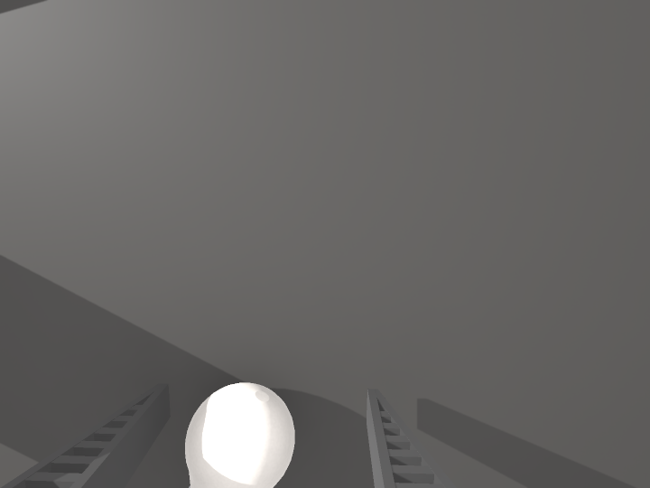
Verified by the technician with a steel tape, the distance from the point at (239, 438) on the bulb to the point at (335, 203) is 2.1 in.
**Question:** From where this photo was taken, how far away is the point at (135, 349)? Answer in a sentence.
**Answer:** The camera is separated from the point at (135, 349) by 3.8 in.

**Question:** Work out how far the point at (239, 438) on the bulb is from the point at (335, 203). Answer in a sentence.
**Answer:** A string stretched from the point at (239, 438) on the bulb to the point at (335, 203) would measure 2.1 in.

